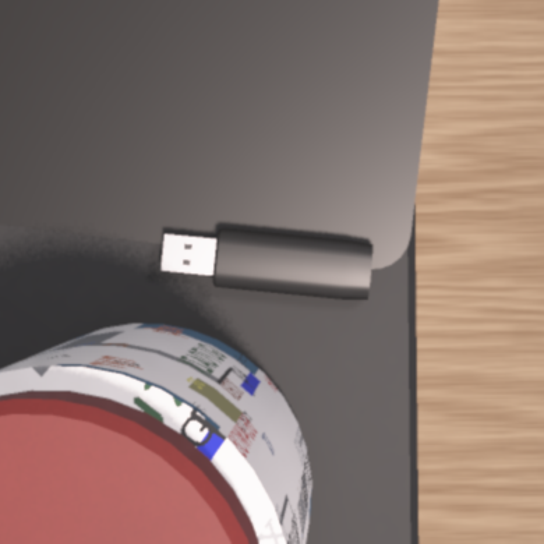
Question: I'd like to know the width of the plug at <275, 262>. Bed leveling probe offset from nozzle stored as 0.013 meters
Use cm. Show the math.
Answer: Depth ≈ 32.3 cm
Opposite edges: (263, 290), (269, 233)
Apparent size = √((269 − 263)² + (290 − 233)²) = 57 px
Focal length ≈ 1450 px
Real size = depth × apparent size / focal length = 32.3 × 57 / 1450 = 1.3 cm
